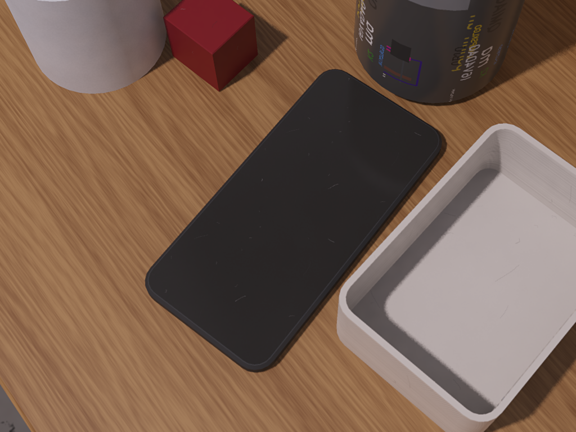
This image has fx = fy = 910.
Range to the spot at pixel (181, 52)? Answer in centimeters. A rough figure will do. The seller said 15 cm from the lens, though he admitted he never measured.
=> 45 cm
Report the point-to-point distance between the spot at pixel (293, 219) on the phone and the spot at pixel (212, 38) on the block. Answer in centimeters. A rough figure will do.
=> 9 cm
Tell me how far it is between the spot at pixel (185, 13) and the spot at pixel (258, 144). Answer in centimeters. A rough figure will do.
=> 7 cm
